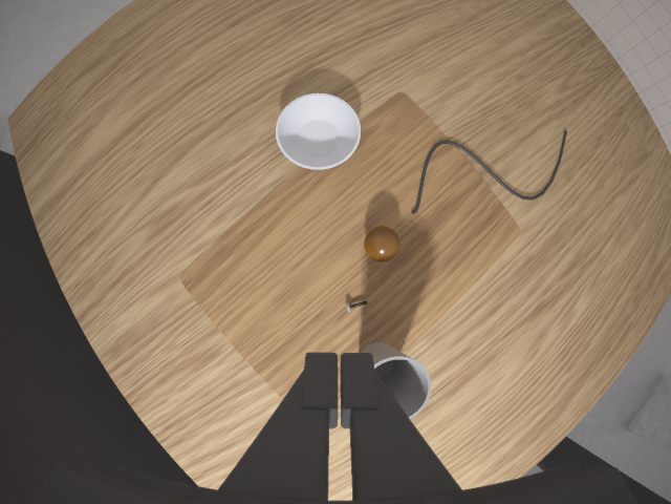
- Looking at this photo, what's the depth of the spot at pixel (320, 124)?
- 0.405 m
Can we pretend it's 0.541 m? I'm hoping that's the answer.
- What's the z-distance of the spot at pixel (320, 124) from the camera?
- 0.405 m
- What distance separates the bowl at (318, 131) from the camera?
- 0.404 m
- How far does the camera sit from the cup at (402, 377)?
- 0.361 m
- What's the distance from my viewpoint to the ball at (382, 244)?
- 0.363 m
